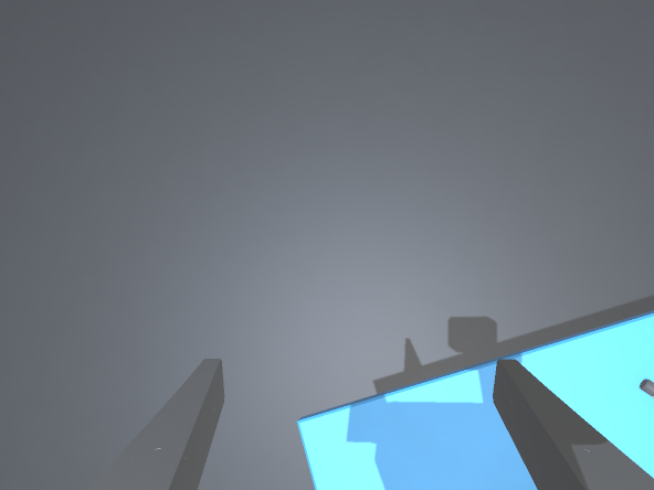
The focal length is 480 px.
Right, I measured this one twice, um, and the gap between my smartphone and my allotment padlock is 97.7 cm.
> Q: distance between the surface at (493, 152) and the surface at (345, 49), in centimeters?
47.9 cm
